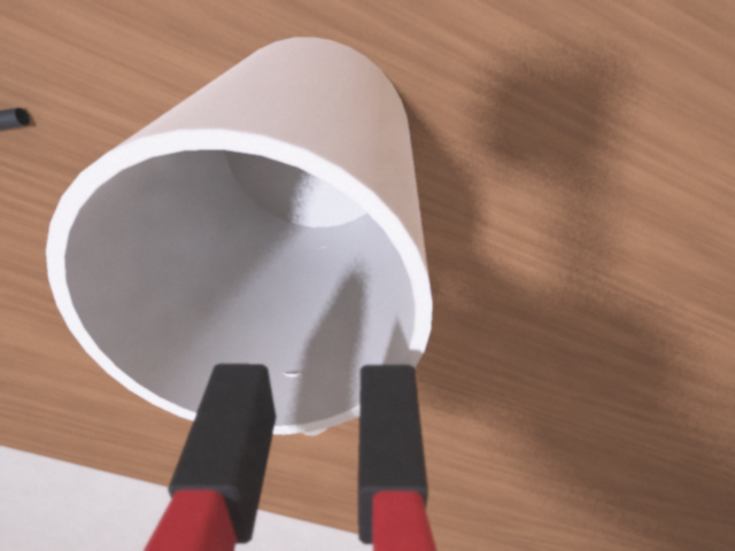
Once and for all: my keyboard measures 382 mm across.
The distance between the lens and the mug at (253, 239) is 168 mm.
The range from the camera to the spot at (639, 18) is 147 mm.
